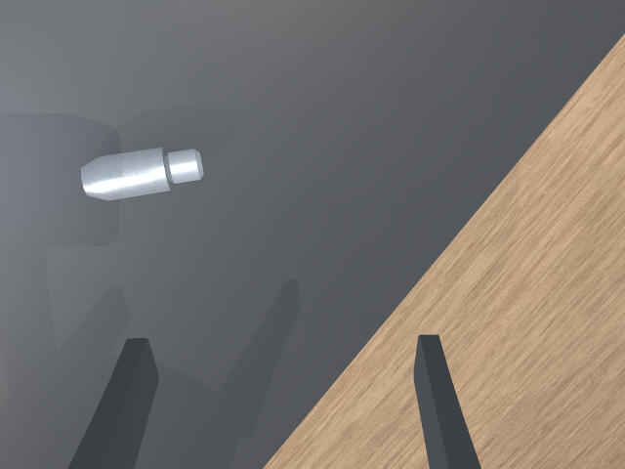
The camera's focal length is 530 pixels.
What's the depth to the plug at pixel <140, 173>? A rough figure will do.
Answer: Approximately 8 inches.
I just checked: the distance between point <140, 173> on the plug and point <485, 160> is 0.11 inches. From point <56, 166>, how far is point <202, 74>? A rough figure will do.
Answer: Approximately 3 inches.
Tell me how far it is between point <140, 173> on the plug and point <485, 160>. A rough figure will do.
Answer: 0.11 inches can't be right. It looks like about 6 inches.
